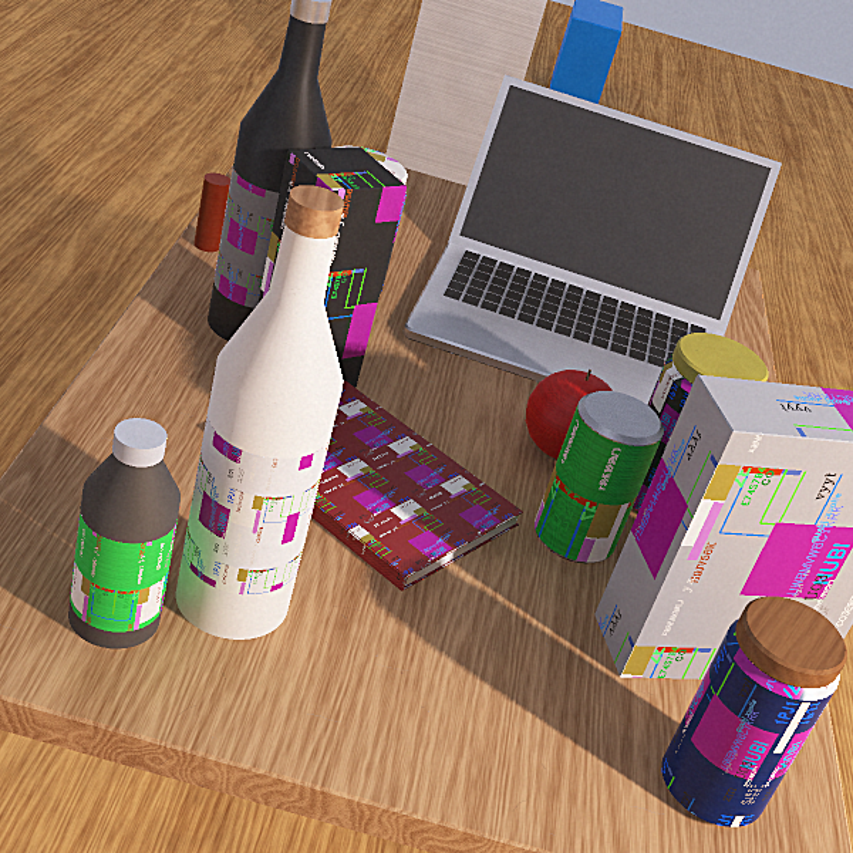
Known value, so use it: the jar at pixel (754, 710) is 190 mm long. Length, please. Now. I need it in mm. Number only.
190
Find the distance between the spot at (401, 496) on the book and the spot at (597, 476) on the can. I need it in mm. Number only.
191
